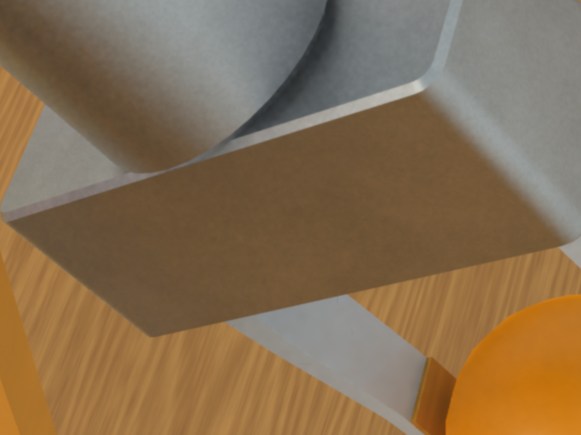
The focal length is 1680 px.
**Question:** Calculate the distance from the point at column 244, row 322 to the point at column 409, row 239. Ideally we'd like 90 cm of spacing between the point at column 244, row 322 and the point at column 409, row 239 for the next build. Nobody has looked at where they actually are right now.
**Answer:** approx. 8.9 cm

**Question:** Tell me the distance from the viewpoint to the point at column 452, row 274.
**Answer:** approx. 163.8 cm

